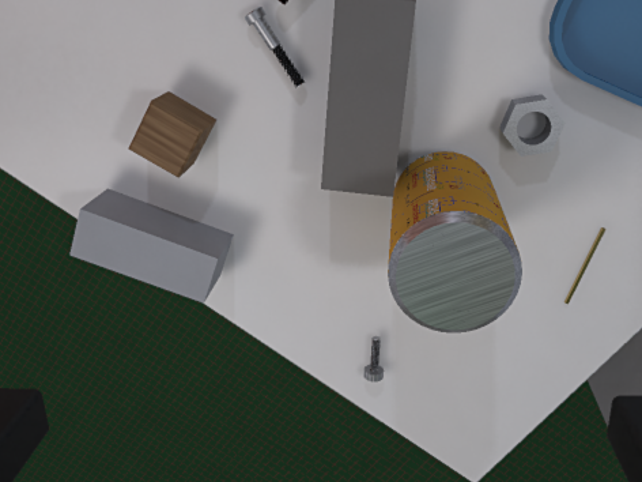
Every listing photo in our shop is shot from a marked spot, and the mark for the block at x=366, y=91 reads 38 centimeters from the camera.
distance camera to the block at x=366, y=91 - 38 centimeters
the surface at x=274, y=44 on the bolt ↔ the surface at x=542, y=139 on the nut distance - 17 centimeters
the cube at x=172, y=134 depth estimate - 41 centimeters
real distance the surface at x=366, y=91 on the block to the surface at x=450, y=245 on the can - 11 centimeters
